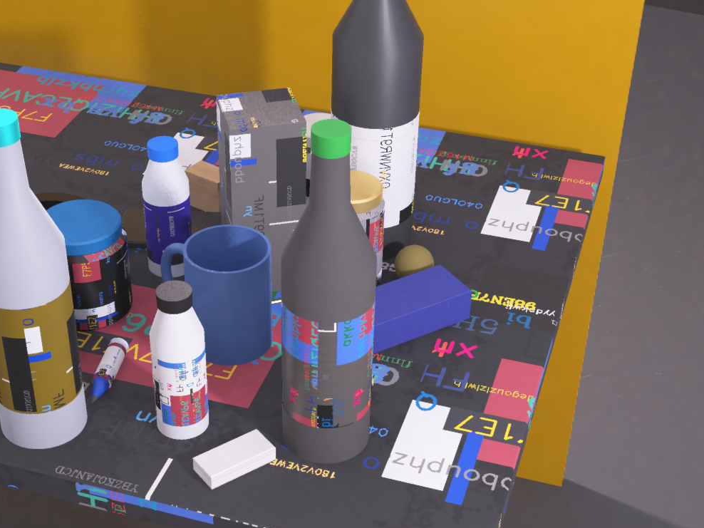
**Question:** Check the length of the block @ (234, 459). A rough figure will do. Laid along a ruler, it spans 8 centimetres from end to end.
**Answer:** 8 centimetres

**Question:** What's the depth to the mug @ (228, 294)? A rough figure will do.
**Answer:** 137 centimetres

